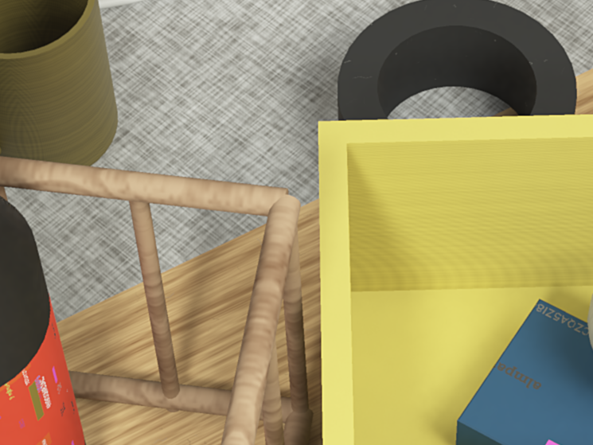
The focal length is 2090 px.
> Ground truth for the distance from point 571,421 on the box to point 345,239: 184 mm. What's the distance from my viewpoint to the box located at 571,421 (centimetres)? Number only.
122.3
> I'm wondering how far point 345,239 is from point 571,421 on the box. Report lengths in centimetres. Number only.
18.4
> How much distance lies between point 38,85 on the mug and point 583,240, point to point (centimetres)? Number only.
35.1
